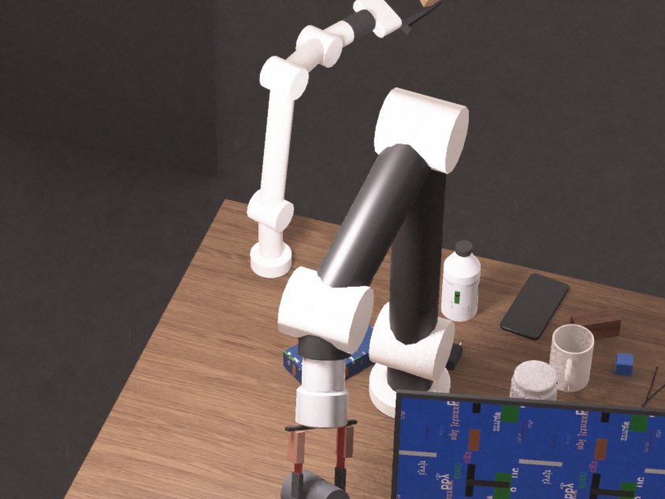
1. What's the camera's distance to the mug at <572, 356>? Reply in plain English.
Seen from the camera, the mug at <572, 356> lies at a depth of 3.71m.
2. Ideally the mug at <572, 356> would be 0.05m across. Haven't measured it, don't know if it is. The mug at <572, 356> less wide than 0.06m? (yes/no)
No.
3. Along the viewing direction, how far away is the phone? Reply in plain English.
The phone sits 3.91m from the camera.
